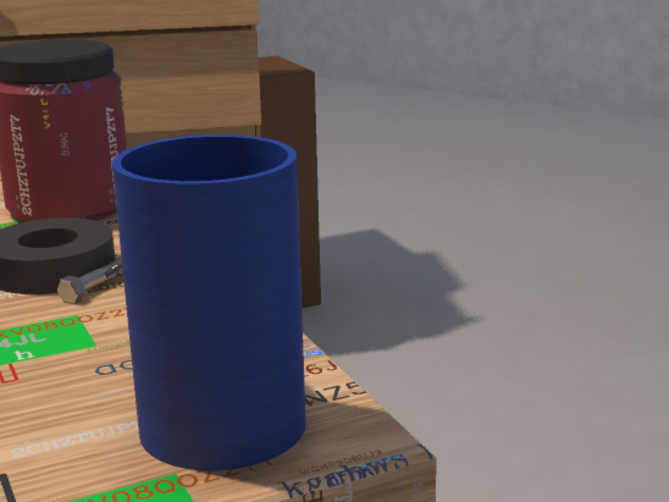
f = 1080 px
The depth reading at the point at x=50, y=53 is 661 millimetres.
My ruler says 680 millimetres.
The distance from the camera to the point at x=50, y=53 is 680 millimetres.
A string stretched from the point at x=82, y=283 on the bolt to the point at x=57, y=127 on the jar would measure 137 millimetres.
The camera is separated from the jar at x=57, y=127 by 672 millimetres.
